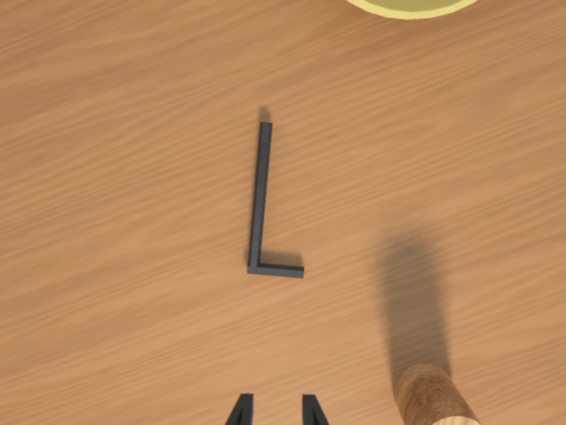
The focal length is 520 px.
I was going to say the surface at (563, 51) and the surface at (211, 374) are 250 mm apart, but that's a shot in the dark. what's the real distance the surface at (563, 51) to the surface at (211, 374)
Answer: Roughly 258 mm in a straight line.
